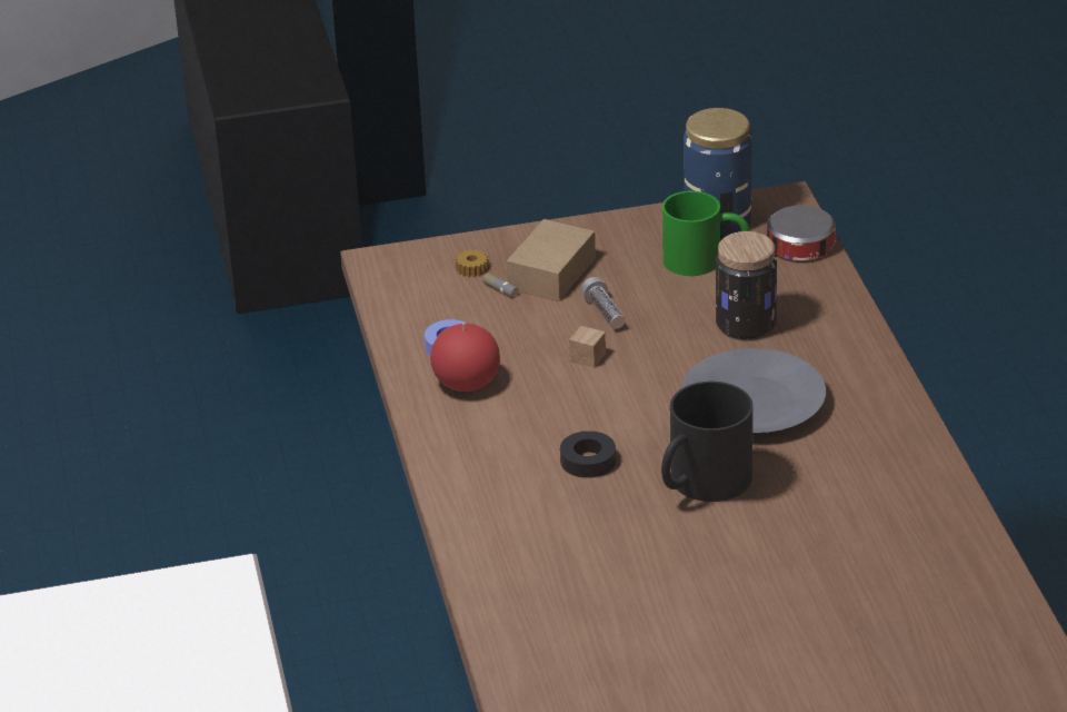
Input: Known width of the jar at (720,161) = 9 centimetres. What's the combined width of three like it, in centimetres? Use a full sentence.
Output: That comes to 27 centimetres.
